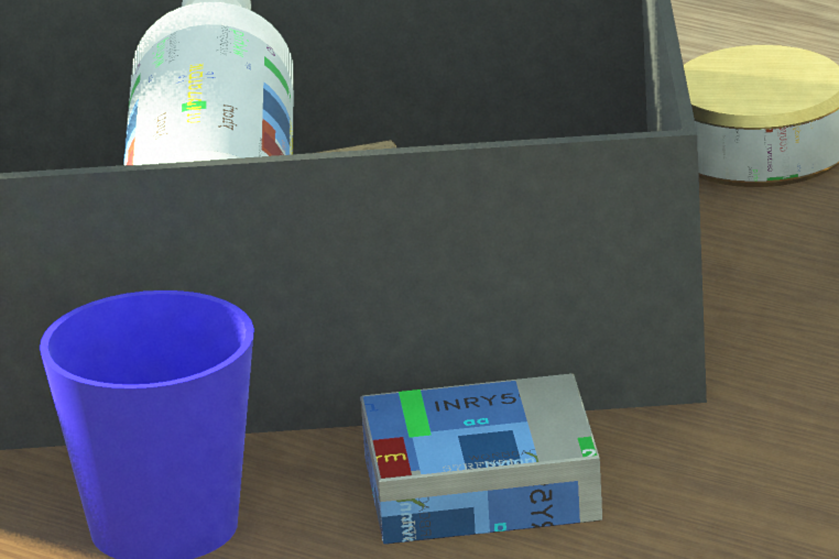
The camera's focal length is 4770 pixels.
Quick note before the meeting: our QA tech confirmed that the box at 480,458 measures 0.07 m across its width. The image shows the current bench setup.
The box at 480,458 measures 0.07 m across.
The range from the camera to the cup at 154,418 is 1.43 m.
